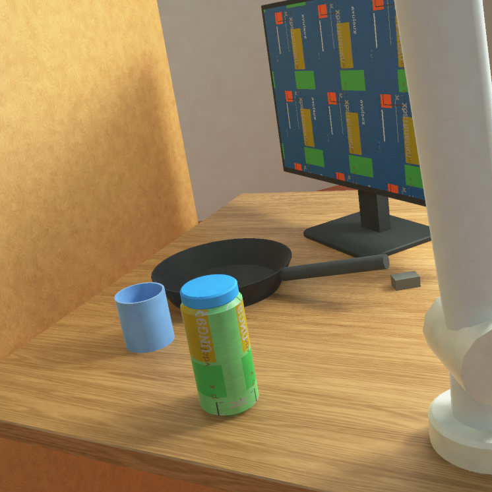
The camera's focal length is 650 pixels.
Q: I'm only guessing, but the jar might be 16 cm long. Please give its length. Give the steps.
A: Distance from the camera ≈ 74.4 cm
Edges: (206, 276), (234, 415)
Size in pixels = sqrt((234 - 206)^2 + (415 - 276)^2) = 142 px
True size = distance from the camera * size in pixels / focal length = 74.4 * 142 / 650 = 16.3 cm
